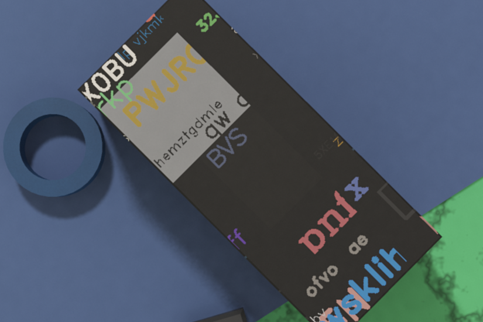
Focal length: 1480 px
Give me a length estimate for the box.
Roughly 15.6cm.

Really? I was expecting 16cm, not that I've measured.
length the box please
Roughly 15.6cm.

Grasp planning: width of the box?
Roughly 6.6cm.

